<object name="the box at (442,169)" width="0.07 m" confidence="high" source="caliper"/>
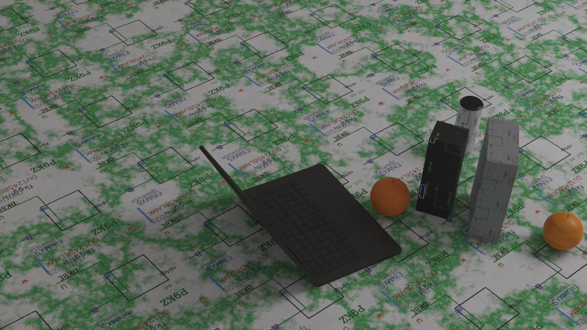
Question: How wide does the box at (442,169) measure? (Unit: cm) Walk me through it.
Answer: Physical span ≈ 7.0 cm, as given
Answer: 7.0 cm
